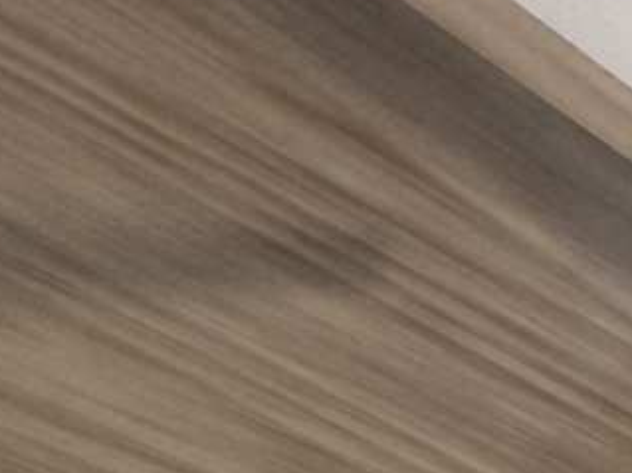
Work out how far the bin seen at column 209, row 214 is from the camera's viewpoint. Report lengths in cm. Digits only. 14
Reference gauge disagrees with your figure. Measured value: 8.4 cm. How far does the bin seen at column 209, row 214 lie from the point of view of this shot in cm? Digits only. 8.4
